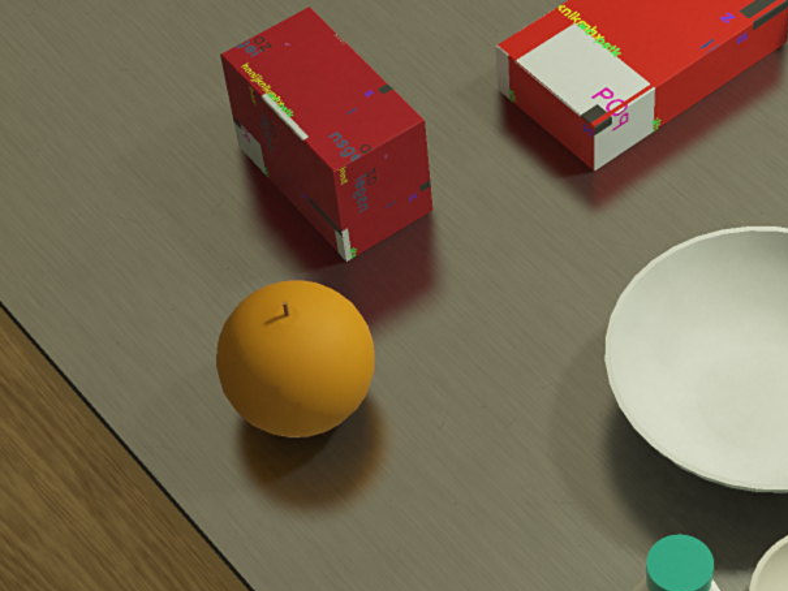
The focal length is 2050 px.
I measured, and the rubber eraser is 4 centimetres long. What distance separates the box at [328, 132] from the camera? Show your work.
Physical size ≈ 14.1 cm
Edge pixels: (245, 41), (413, 221)
Apparent size = √((413 − 245)² + (221 − 41)²) = 246 px
Distance from the camera = focal length × physical size / apparent size = 2050 × 14.1 / 246 = 117.5 cm
